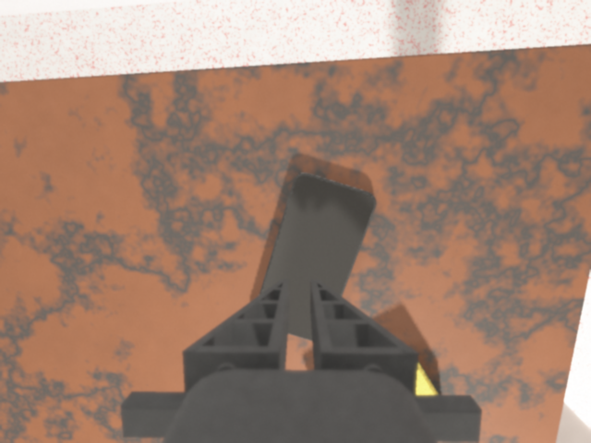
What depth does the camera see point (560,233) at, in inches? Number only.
10.4
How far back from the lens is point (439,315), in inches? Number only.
11.4
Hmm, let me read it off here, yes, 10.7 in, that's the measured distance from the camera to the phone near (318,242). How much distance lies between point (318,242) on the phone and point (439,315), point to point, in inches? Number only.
5.4
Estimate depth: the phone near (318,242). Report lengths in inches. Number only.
10.7
